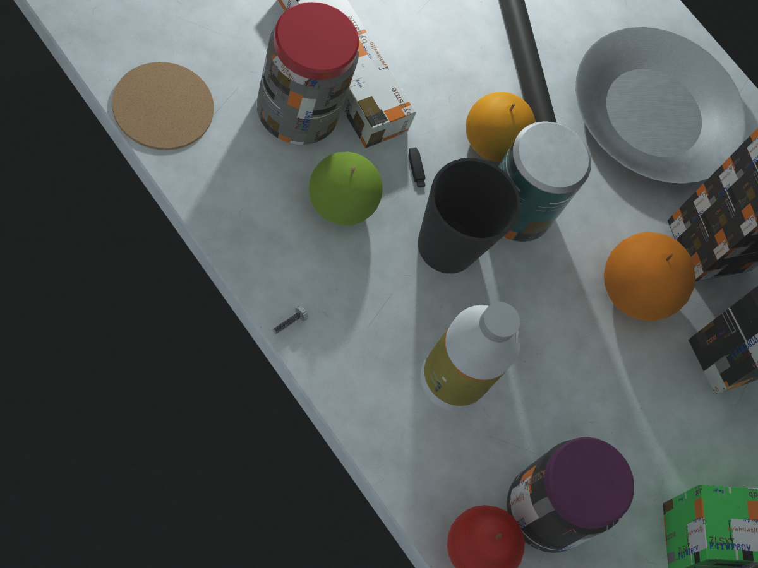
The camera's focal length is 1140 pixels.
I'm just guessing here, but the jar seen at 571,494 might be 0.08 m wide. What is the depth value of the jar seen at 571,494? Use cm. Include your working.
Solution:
Physical size ≈ 7.6 cm
Opposite edges: (547, 451), (595, 535)
Apparent size = √((595 - 547)² + (535 - 451)²) = 97 px
Distance from the camera = focal length · physical size / apparent size = 1140 · 7.6 / 97 = 89.3 cm
